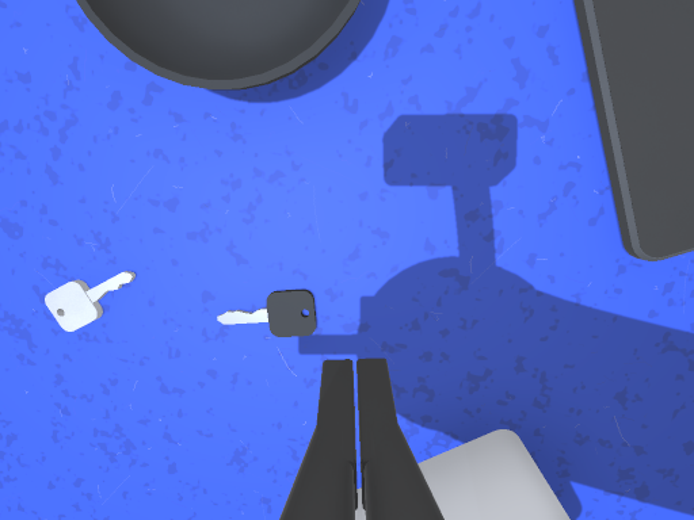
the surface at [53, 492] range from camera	194 millimetres
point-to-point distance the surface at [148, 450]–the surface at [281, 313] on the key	112 millimetres
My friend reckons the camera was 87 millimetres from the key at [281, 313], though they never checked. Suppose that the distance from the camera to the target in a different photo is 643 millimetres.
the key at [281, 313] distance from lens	161 millimetres
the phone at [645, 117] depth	131 millimetres
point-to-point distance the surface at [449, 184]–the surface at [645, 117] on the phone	76 millimetres
